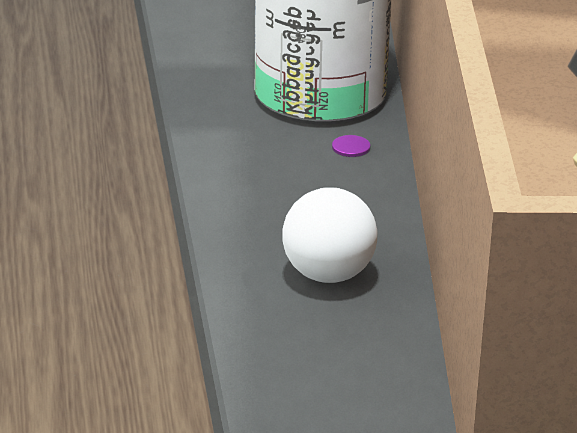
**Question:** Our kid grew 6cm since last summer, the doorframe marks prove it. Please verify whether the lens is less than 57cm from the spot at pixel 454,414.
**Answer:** nope

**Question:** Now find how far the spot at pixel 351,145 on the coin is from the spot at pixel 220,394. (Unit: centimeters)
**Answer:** 20.1cm

